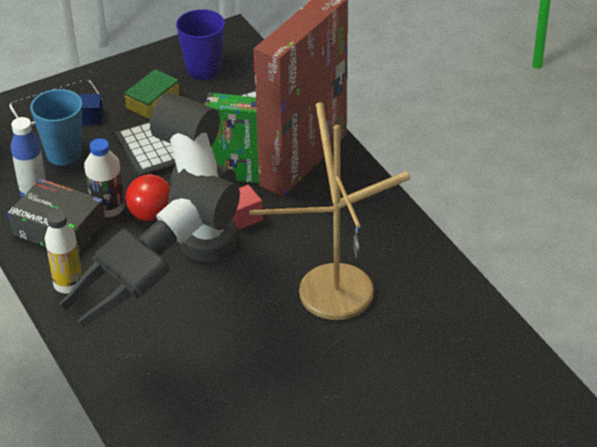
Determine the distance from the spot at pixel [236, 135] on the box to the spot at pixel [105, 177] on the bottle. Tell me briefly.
Around 0.23 m.
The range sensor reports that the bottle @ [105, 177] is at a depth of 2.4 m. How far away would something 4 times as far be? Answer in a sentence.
That would be 9.6 m.
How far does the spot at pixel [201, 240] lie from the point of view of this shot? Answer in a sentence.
The depth is 2.36 m.
